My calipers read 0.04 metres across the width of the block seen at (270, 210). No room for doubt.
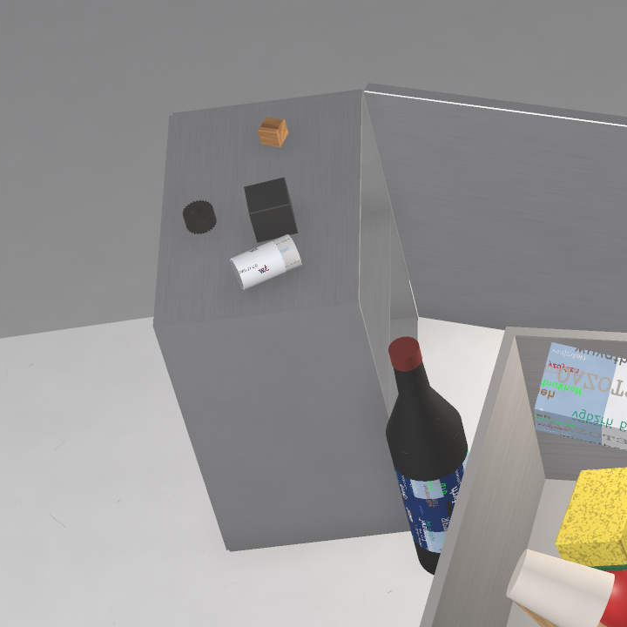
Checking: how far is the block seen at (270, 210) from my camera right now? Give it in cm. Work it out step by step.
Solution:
Actual span ≈ 4.0 cm (given)
Edge pixels: (249, 215), (292, 204)
Span in the image = √((292 - 249)² + (215 - 204)²) = 44 px
Focal length ≈ 3270 px
Distance = focal length × actual span / span in the image = 3270 × 4.0 / 44 = 297.3 cm
